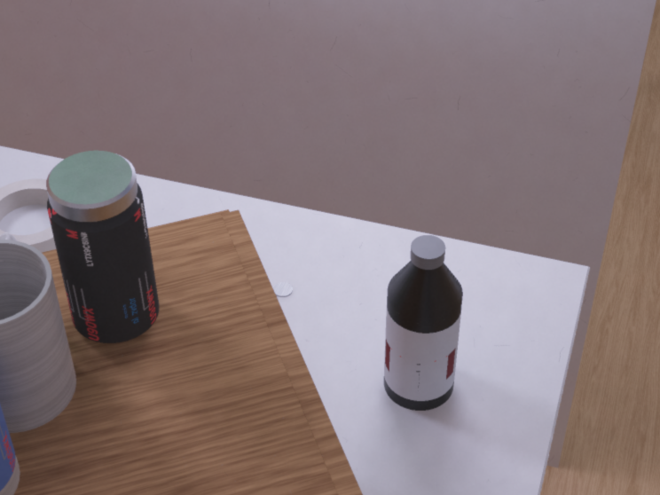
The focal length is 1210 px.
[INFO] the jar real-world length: 0.136 m
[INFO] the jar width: 0.059 m
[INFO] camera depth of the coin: 1.256 m
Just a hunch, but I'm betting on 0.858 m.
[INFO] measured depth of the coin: 1.256 m
